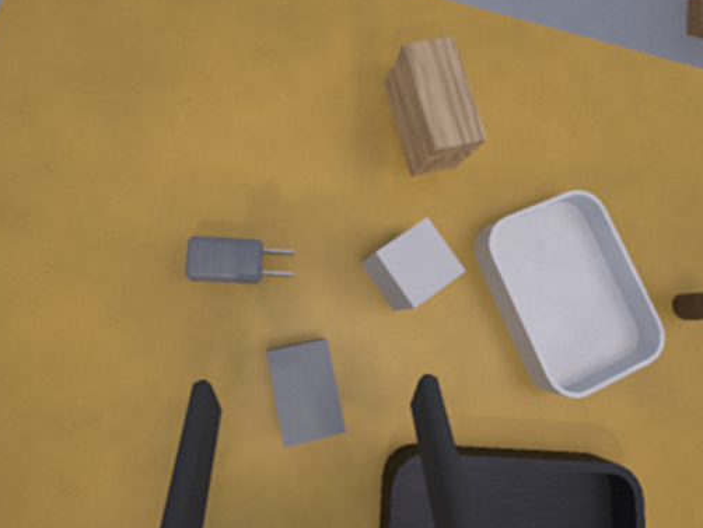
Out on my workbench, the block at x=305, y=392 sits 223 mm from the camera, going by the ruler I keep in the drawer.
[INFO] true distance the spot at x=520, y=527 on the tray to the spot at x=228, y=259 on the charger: 259 mm.
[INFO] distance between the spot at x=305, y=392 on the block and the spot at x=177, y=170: 171 mm.
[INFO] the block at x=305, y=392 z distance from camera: 223 mm.
